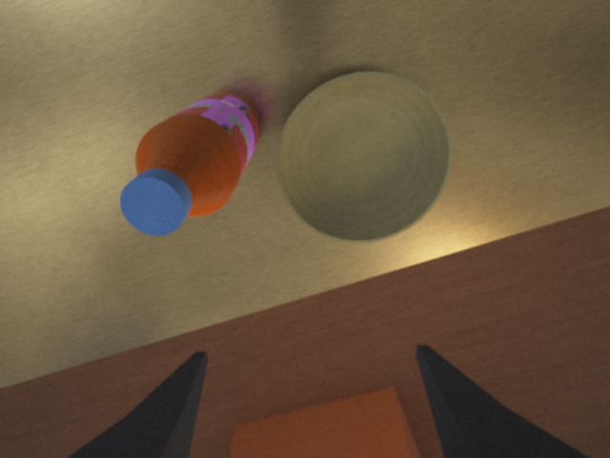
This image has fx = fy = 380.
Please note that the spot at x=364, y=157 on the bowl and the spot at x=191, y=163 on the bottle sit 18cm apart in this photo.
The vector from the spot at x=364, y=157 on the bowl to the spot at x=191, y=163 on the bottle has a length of 18cm.
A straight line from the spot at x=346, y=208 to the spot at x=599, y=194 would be 23cm long.
